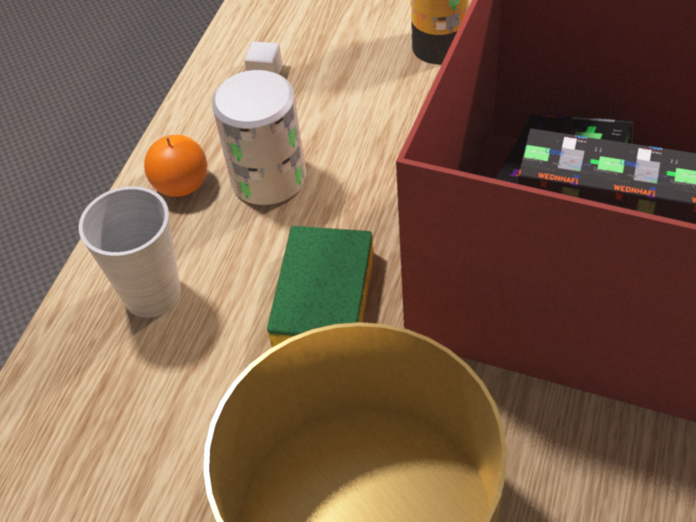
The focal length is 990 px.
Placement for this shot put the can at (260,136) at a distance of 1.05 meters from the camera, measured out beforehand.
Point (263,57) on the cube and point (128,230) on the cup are 0.33 meters apart.
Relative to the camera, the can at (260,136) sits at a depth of 1.05 meters.
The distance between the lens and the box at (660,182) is 0.89 meters.
